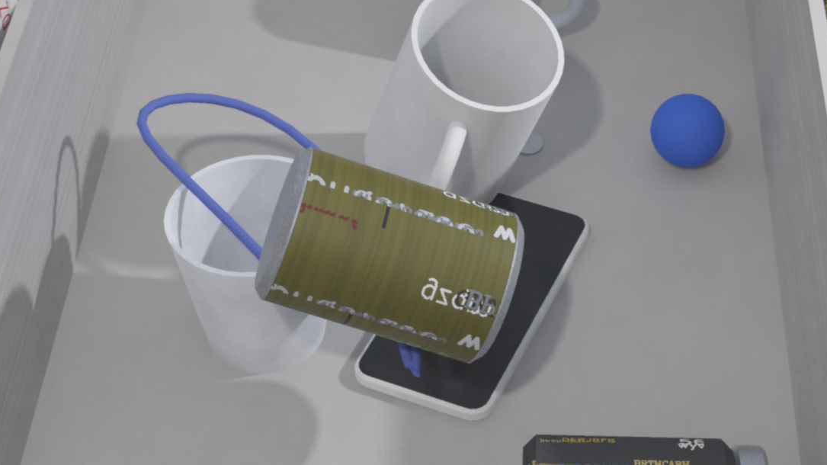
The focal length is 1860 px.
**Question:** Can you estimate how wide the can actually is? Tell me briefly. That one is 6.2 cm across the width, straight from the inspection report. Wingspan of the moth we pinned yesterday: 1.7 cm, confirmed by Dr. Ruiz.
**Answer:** 6.2 cm wide.

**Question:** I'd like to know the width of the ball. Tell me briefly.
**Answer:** 3.6 cm wide.

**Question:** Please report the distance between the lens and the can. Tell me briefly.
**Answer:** 71.3 cm.

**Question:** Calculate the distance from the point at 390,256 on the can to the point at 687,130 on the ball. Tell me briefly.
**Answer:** 23.7 cm

